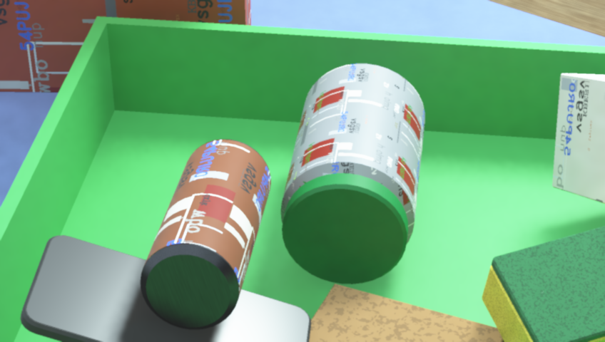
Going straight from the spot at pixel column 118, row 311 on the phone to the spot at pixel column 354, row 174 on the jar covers 165 millimetres.
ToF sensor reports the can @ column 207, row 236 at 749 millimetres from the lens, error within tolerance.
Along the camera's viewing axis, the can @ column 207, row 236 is 749 millimetres out.
